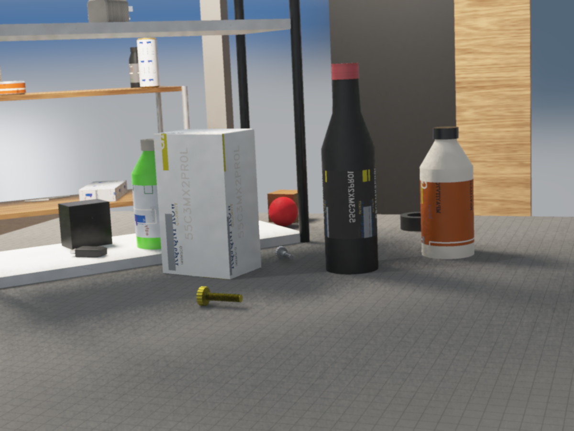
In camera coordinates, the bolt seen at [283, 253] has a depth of 1125mm.
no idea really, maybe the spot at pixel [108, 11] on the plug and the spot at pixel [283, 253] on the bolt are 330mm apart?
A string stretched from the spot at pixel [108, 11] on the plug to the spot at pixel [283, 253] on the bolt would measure 360mm.
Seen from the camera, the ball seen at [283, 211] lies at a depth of 1337mm.
